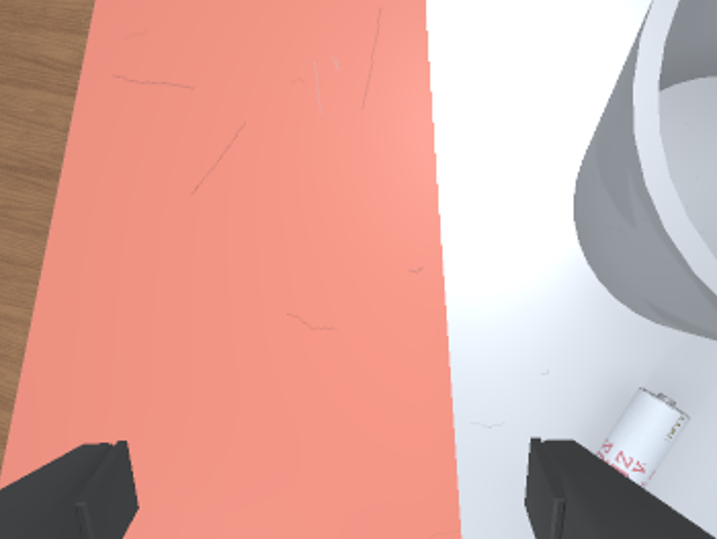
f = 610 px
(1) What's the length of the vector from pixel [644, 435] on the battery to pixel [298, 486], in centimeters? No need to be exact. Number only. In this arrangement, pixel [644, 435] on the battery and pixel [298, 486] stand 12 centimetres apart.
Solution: 12
